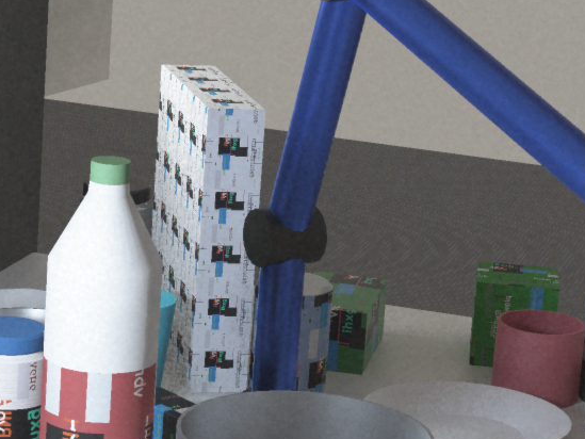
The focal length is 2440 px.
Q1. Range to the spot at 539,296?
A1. 2.45 m

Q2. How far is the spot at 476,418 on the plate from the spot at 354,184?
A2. 4.01 m

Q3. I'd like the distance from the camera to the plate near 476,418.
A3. 2.29 m

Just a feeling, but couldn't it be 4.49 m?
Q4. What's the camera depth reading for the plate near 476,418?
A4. 2.29 m

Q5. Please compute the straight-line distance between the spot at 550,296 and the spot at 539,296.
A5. 0.01 m

